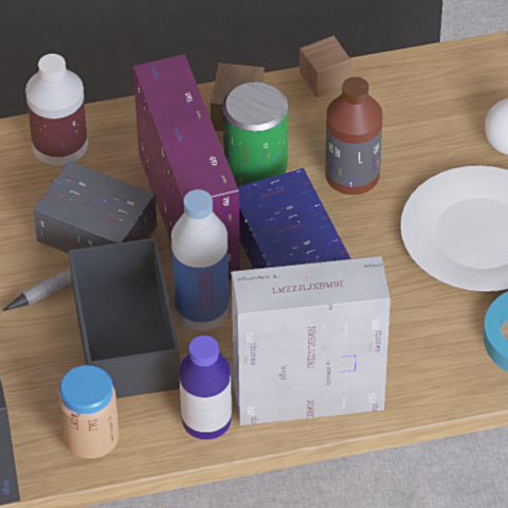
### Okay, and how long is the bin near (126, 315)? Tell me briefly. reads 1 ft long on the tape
From what you told me, 1 ft.

